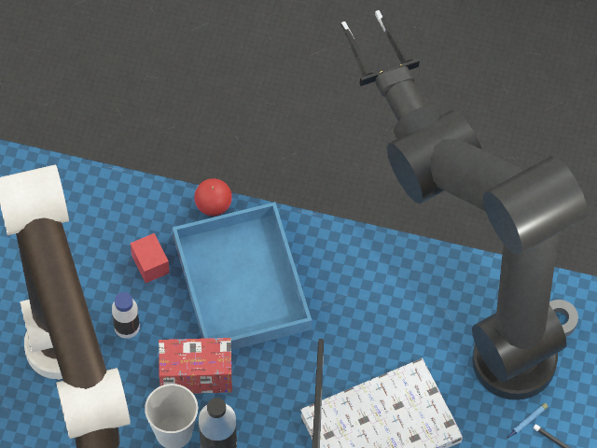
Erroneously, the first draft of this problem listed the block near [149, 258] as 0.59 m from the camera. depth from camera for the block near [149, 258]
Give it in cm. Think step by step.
Real size ≈ 6.9 cm
Endpoints: (141, 239), (158, 276)
Apparent size = √((158 − 141)² + (276 − 239)²) = 41 px
Focal length ≈ 2660 px
Distance from the camera = focal length × real size ÷ apparent size = 2660 × 6.9 ÷ 41 = 447.7 cm
